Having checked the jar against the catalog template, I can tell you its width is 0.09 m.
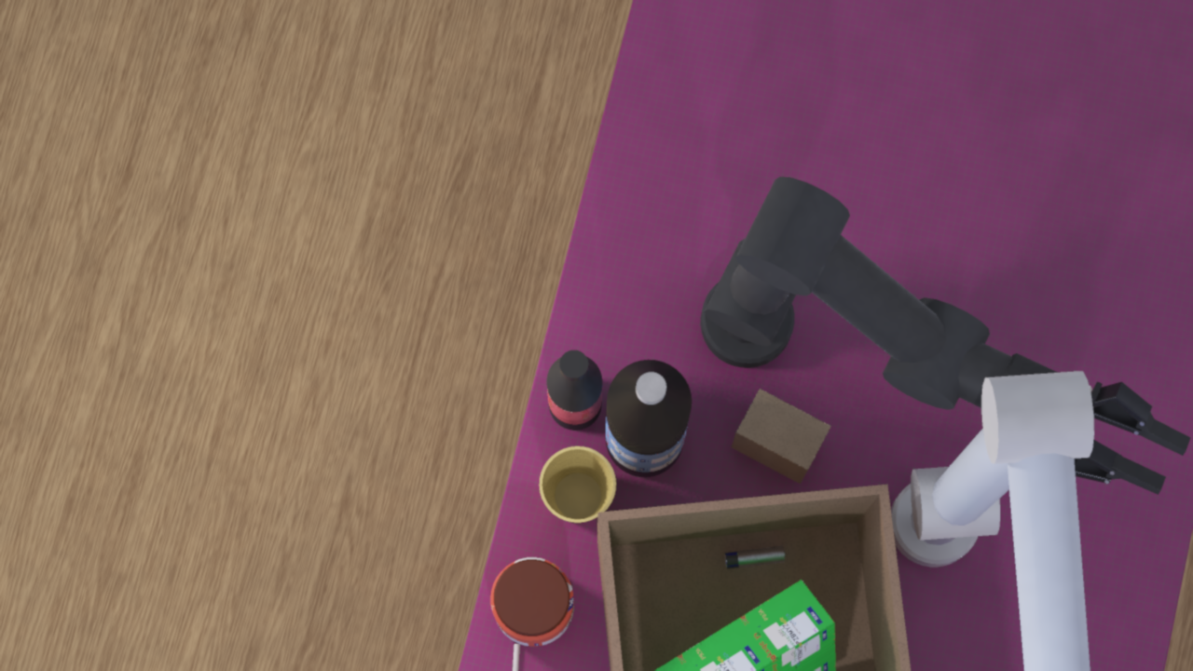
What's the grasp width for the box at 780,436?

0.09 m

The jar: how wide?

0.09 m

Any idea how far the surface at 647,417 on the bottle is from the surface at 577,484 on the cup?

0.28 m

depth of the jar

2.68 m

